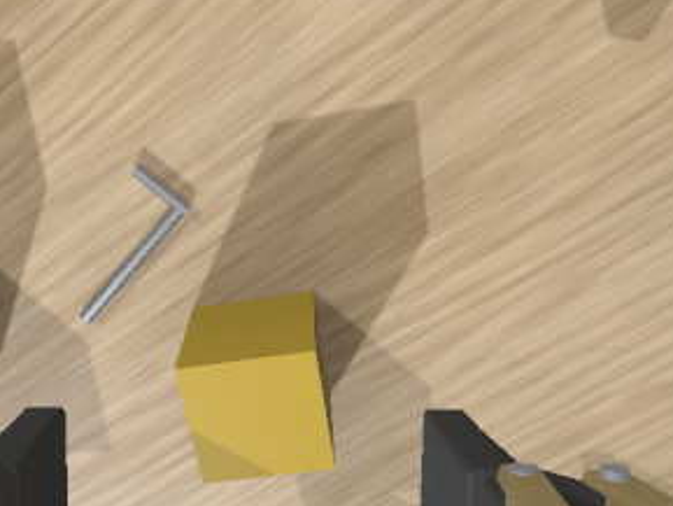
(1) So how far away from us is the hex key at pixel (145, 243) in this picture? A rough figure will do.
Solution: 20 centimetres
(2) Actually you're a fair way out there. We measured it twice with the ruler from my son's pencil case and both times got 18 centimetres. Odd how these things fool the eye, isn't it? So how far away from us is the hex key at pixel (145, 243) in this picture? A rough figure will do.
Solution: 18 centimetres
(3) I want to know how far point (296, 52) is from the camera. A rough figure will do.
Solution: 17 centimetres
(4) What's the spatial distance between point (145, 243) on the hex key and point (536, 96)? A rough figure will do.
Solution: 10 centimetres
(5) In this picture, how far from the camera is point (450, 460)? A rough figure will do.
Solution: 13 centimetres
